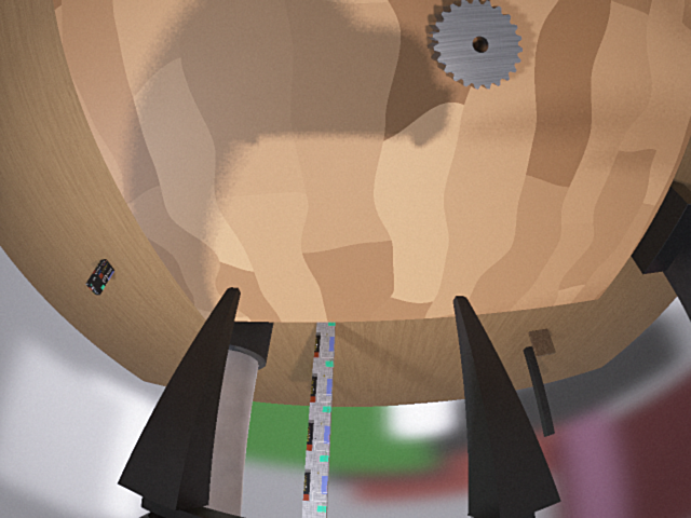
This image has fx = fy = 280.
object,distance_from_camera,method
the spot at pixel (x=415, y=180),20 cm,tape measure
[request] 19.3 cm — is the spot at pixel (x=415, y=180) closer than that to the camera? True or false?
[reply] False
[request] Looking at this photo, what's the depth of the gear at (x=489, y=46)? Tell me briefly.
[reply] 11.3 cm from the camera.
